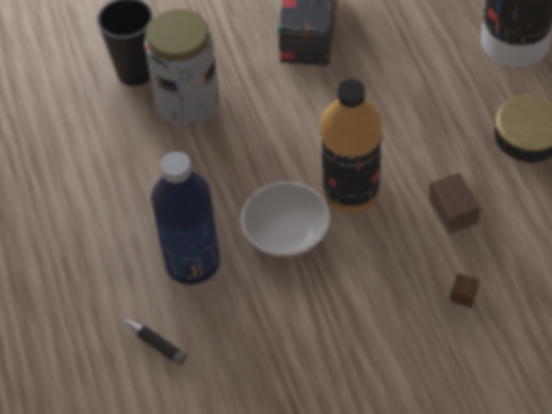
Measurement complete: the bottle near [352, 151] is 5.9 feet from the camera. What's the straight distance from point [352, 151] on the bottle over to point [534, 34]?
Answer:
It comes to 1.3 feet.
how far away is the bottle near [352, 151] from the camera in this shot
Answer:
The camera is 5.9 feet from the bottle near [352, 151].
